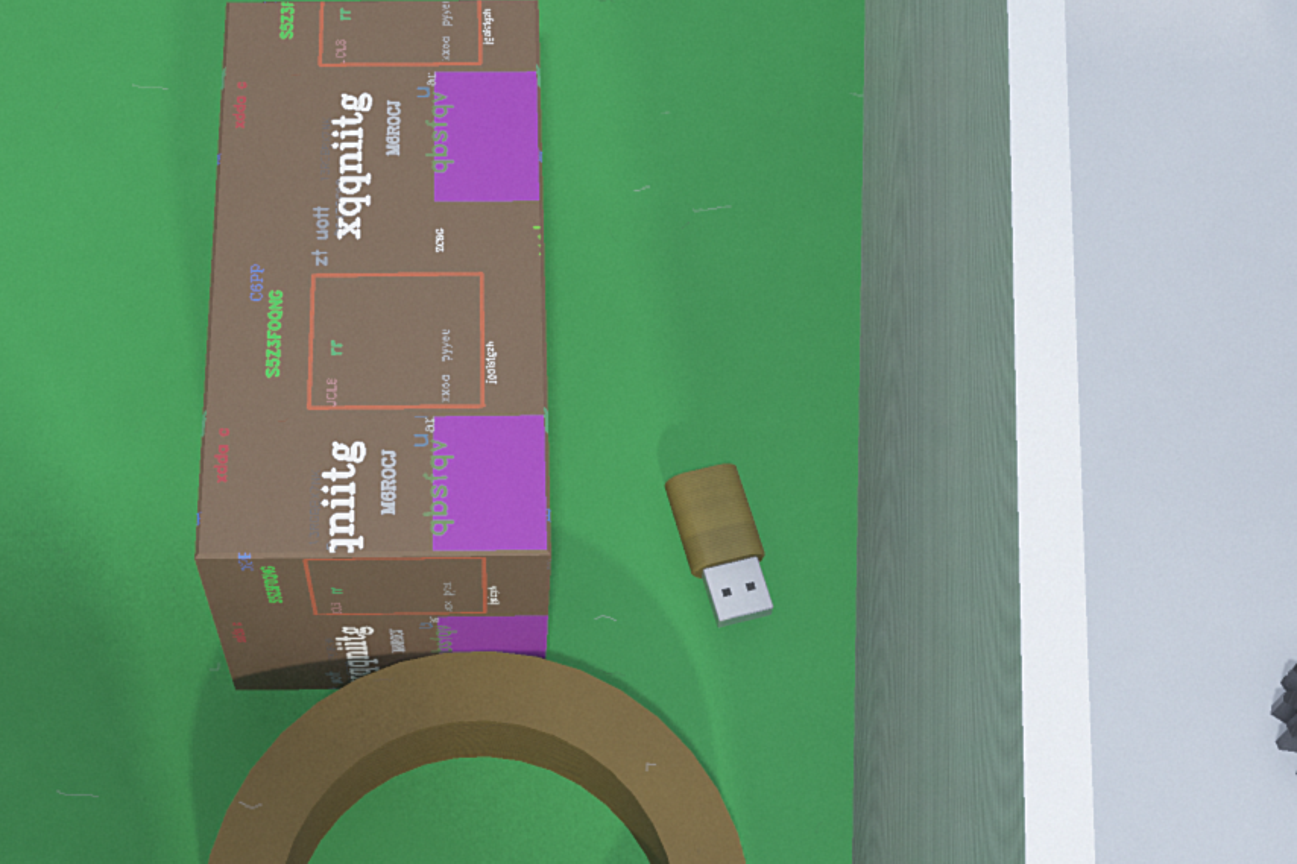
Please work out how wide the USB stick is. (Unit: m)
0.016 m
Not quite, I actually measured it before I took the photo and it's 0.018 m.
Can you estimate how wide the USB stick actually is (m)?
0.018 m
